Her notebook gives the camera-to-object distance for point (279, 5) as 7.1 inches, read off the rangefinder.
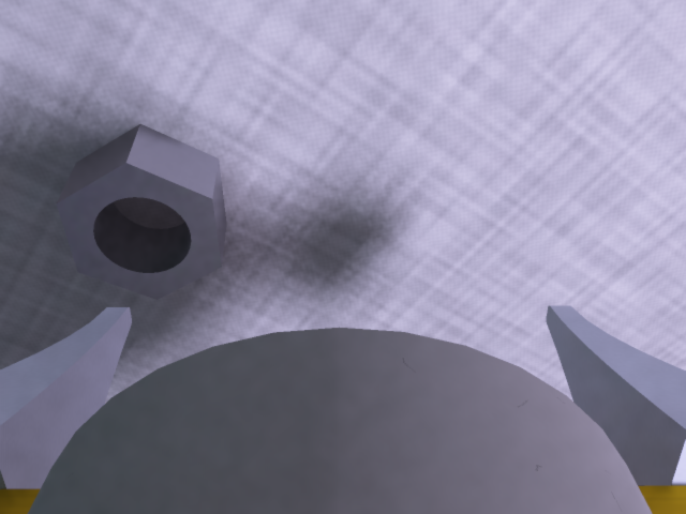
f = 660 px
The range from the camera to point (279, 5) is 7.1 inches.
